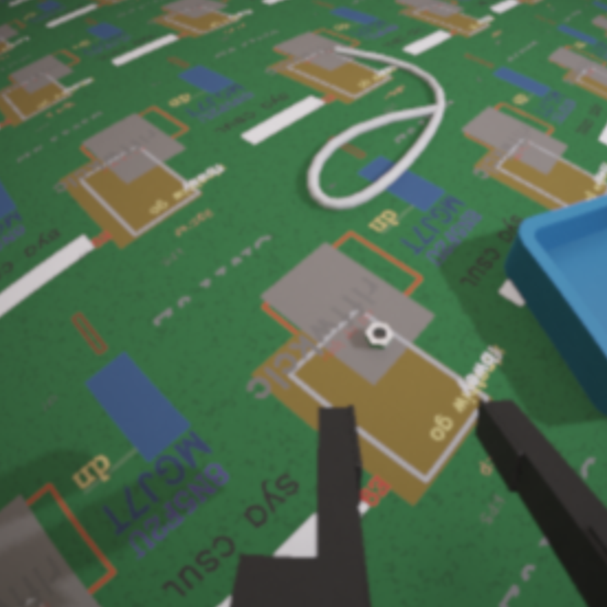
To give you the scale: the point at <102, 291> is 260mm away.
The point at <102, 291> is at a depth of 260mm.
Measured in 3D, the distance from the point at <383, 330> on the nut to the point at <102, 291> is 158mm.
